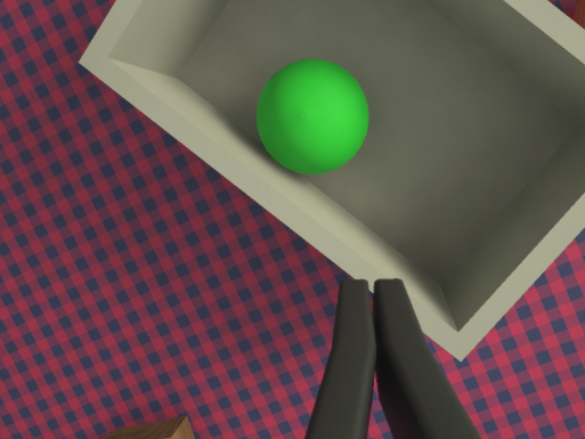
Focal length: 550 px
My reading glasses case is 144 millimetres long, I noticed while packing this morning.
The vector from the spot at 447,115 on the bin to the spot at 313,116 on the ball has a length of 65 millimetres.
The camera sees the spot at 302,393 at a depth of 253 millimetres.
